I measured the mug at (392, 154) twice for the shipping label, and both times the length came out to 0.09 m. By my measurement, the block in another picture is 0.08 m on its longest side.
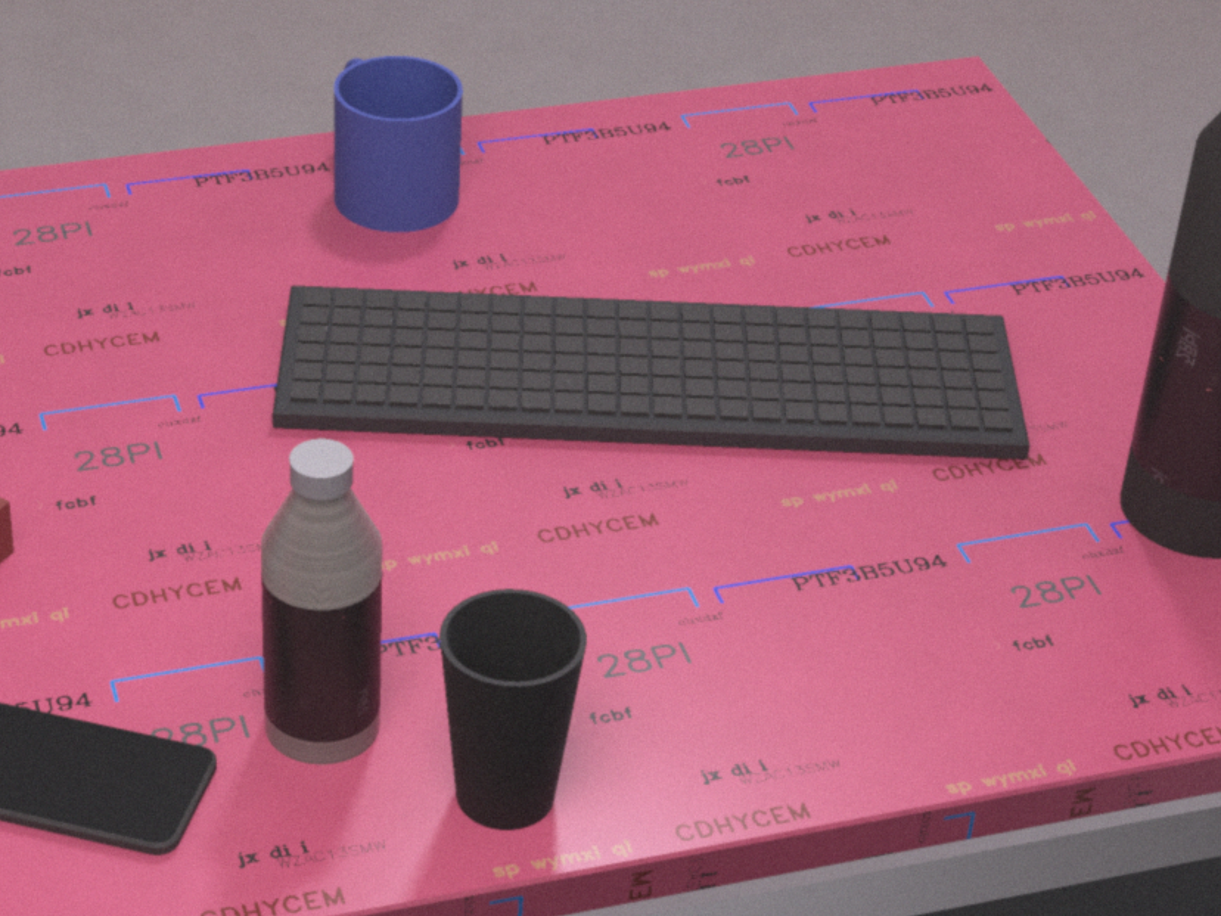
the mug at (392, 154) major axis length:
0.09 m
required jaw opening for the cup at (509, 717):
0.05 m
